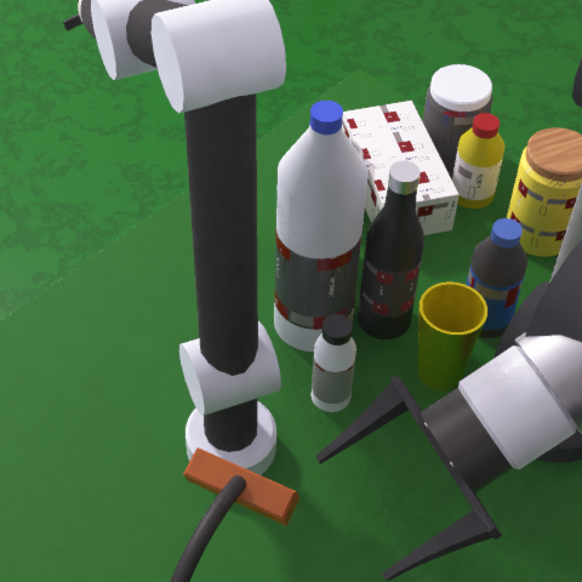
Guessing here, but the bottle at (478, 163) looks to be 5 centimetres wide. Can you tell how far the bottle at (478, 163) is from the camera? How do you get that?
Real size ≈ 5.2 cm
Edge pixels: (456, 156), (500, 165)
Apparent size = sqrt((500 - 456)^2 + (165 - 156)^2) = 45 px
Focal length ≈ 1190 px
Depth = focal length * real size / apparent size = 1190 * 5.2 / 45 = 137.5 cm
